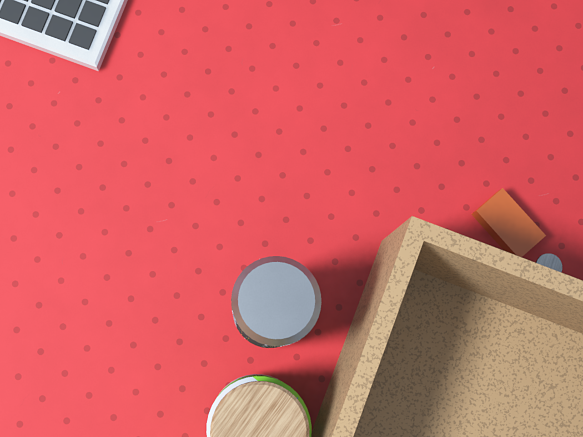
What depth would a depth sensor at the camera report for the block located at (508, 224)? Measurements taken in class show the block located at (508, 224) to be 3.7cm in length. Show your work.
Physical size ~ 3.7 cm (given)
Edges: (486, 200), (530, 249)
Apparent size = sqrt((530 - 486)**2 + (249 - 200)**2) = 66 px
Focal length ~ 910 px
Depth = focal length * physical size / apparent size = 910 * 3.7 / 66 = 51.0 cm
